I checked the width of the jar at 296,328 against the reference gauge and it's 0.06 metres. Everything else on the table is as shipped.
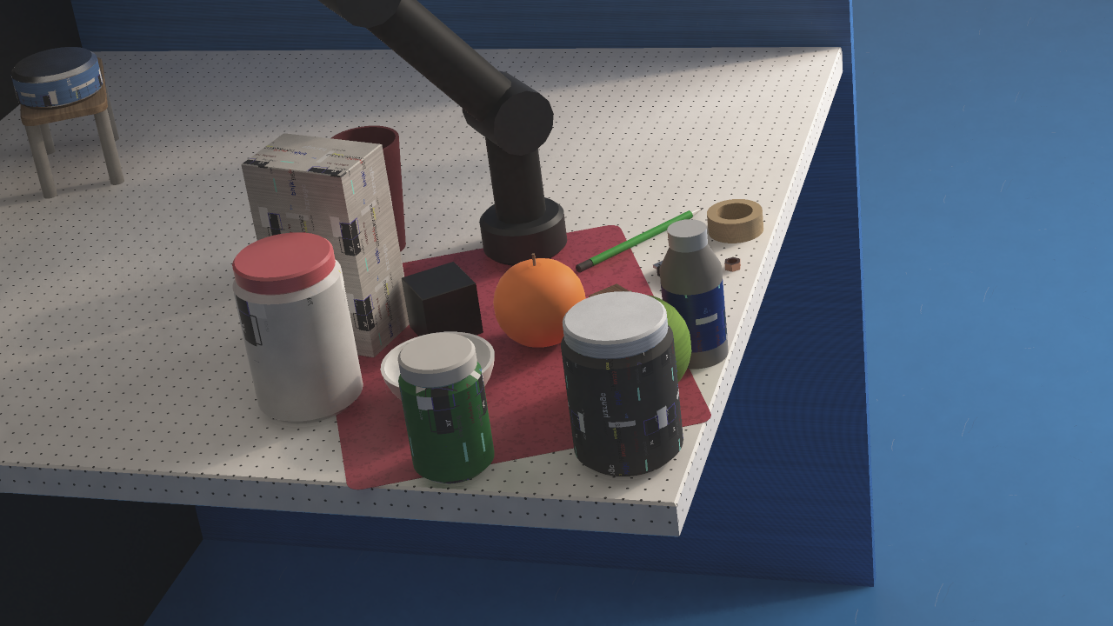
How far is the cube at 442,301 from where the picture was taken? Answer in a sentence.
Seen from the camera, the cube at 442,301 lies at a depth of 1.15 metres.

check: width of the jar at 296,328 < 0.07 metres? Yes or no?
yes

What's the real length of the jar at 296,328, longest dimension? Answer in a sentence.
The true length of the jar at 296,328, not its pixel size, is 0.11 metres.

